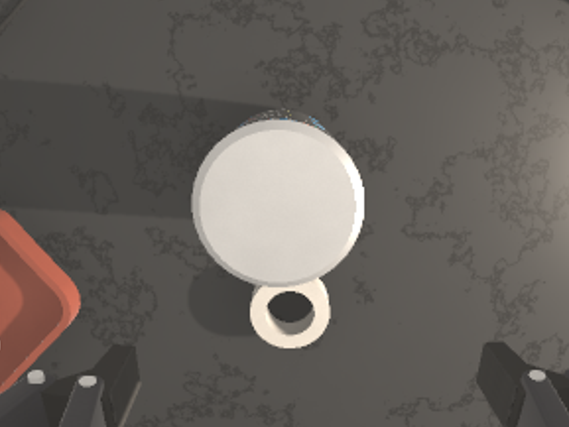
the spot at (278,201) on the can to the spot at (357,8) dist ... 6 inches
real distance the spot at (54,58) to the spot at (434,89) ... 10 inches
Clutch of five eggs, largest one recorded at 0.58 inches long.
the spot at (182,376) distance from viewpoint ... 14 inches
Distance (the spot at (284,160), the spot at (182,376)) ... 9 inches
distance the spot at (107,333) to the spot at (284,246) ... 8 inches
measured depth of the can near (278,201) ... 8 inches
